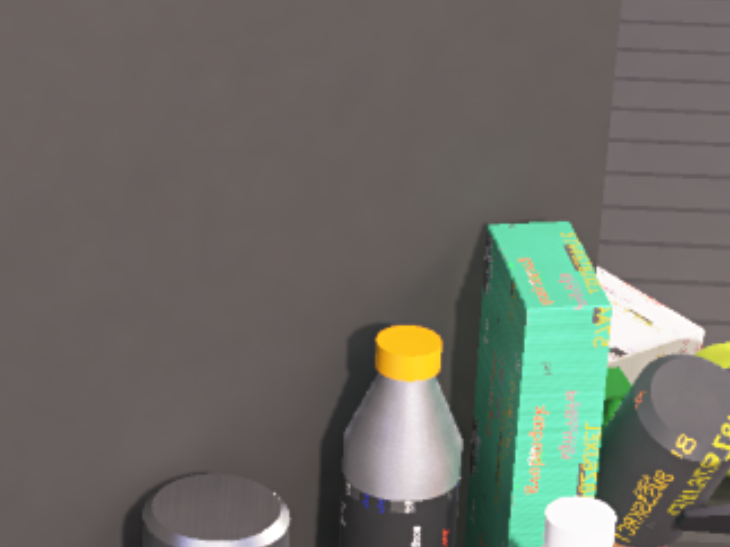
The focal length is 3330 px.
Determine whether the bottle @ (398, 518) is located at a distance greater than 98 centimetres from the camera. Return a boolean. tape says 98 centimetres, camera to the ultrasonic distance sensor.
true
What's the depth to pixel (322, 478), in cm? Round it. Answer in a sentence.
It's roughly 159 centimetres from the lens.
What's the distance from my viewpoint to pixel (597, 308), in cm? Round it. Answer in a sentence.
The camera is 152 centimetres from pixel (597, 308).
